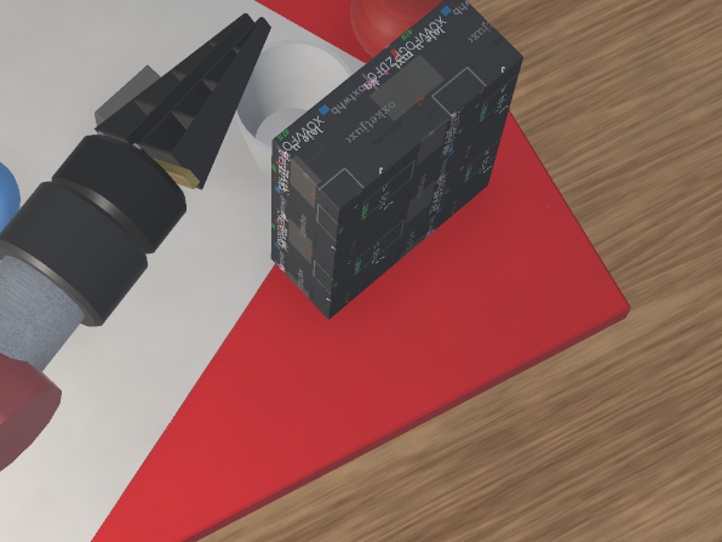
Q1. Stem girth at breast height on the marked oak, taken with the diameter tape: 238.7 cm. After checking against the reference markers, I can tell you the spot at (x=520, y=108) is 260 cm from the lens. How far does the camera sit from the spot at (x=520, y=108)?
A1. 260 cm

